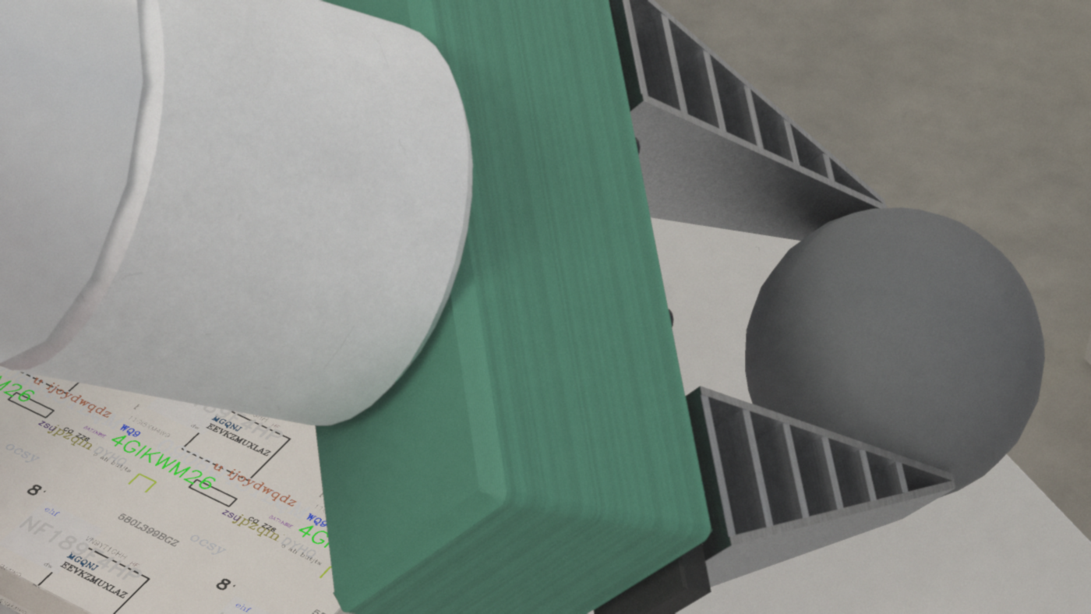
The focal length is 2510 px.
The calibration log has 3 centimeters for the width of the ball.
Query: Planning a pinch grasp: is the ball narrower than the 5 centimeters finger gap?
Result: Yes
